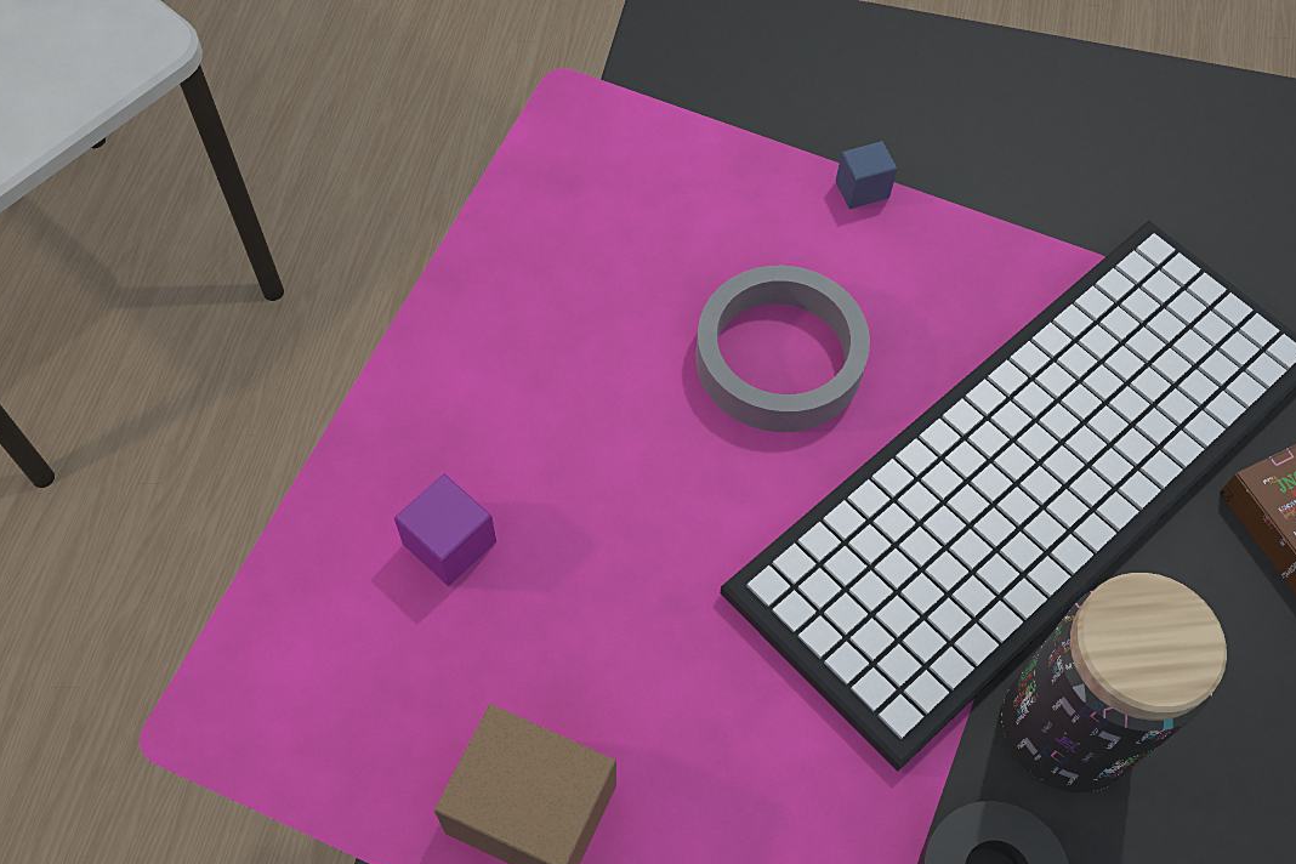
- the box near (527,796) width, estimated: 71 mm
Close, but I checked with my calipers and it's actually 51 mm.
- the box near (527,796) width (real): 51 mm
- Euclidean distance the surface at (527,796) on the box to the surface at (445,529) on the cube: 109 mm
